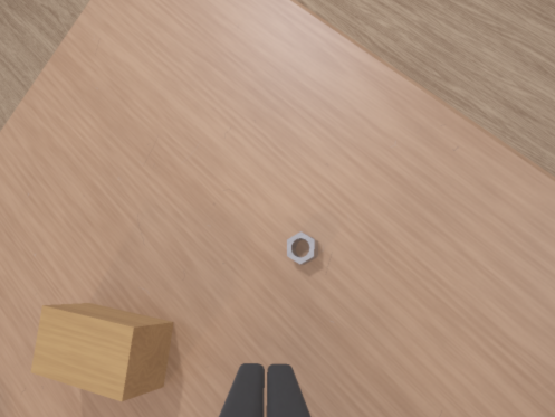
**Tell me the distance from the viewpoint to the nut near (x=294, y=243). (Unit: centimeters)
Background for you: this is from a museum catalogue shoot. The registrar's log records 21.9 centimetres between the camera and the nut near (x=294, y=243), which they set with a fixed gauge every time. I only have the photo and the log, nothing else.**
21.9cm.

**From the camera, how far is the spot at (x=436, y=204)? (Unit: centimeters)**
Approx. 20.4cm.

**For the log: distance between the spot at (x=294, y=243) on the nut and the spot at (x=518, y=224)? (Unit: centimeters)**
Approx. 9.3cm.

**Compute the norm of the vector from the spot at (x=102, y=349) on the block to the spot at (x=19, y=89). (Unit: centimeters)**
Approx. 141.4cm.

